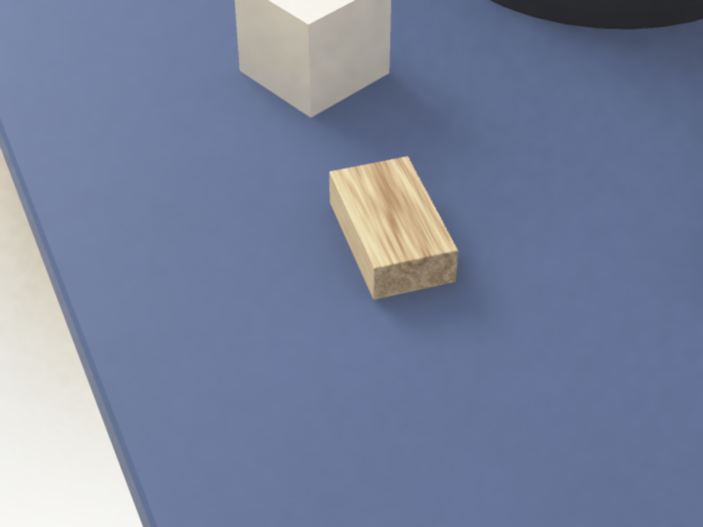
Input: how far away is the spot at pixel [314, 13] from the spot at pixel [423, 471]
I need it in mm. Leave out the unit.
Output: 225
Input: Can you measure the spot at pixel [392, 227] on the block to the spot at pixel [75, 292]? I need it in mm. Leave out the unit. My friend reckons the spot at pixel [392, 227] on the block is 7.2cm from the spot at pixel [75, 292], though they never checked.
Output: 132
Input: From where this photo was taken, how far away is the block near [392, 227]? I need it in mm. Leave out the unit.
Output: 536
